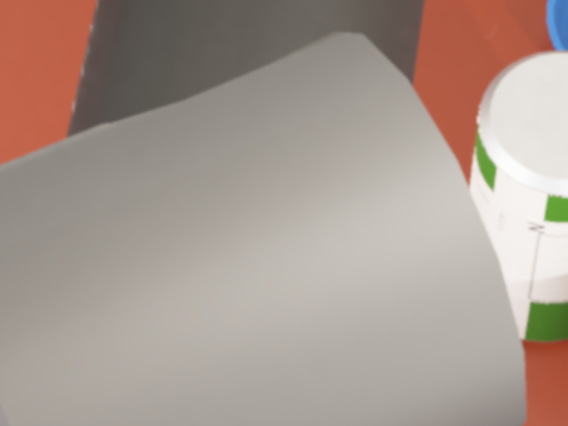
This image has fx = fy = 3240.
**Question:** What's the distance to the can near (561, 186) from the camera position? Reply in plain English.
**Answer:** The camera depth at the can near (561, 186) is 122.9 cm.

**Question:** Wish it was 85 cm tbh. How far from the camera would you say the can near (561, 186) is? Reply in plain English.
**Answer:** The z-distance from the camera to the can near (561, 186) is 122.9 cm.

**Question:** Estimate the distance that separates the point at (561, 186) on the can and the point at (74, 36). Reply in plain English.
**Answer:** Between the point at (561, 186) on the can and the point at (74, 36), the distance is 27.3 cm.

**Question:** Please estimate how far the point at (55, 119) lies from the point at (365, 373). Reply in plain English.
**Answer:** The direct distance between the point at (55, 119) and the point at (365, 373) works out to 78 cm.

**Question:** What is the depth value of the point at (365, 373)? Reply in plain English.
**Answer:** The point at (365, 373) sits 61.7 cm from the camera.

